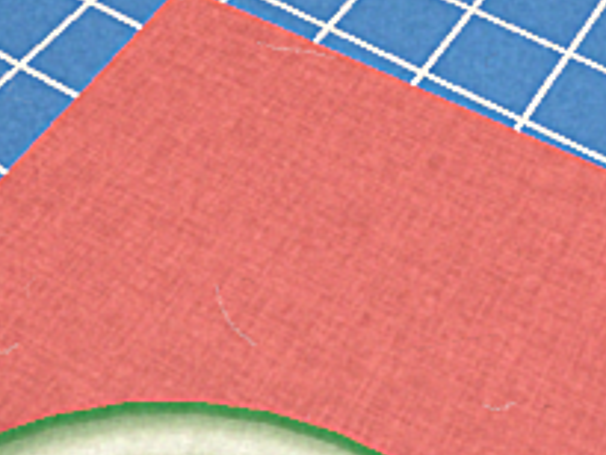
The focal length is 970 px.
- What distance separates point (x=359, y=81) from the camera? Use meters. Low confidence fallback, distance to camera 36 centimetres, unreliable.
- 0.26 m
